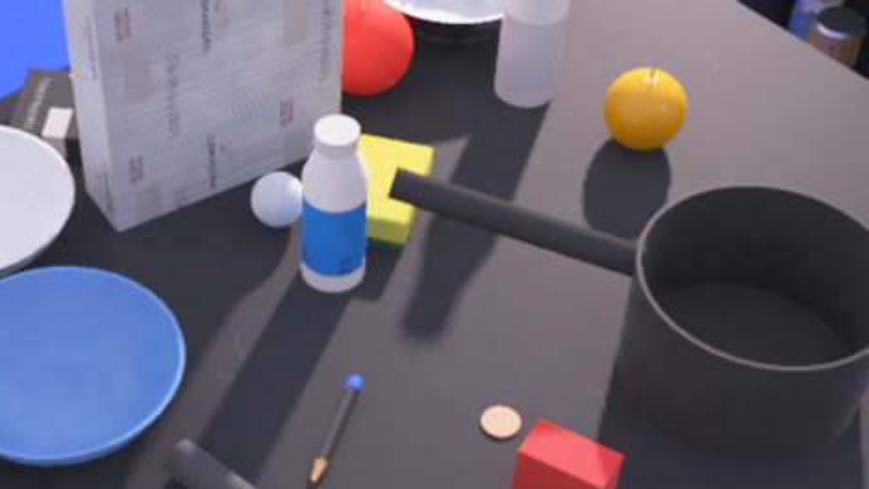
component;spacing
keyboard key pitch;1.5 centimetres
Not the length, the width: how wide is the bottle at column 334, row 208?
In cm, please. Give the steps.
Depth ≈ 110.3 cm
Edges: (302, 203), (365, 203)
Apparent size = 365 − 302 = 63 px
Focal length ≈ 1610 px
True size = depth × apparent size ÷ focal length = 110.3 × 63 ÷ 1610 = 4.3 cm
